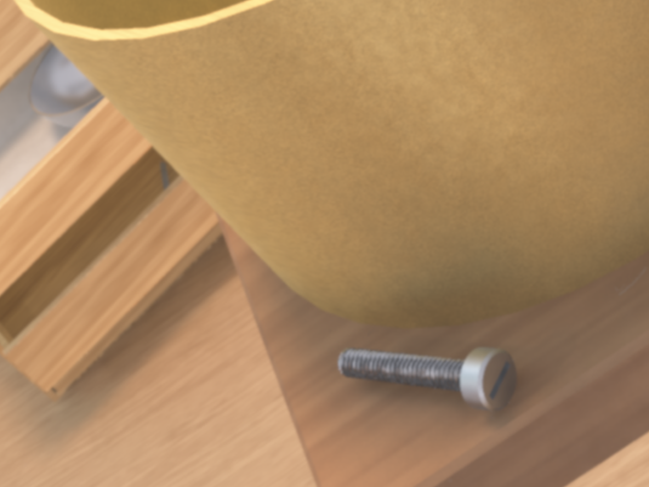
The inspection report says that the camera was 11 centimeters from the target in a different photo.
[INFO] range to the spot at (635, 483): 161.1 centimeters
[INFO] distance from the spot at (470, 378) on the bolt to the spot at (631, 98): 7.6 centimeters
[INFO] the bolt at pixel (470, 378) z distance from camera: 41.4 centimeters
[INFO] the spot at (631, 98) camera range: 40 centimeters
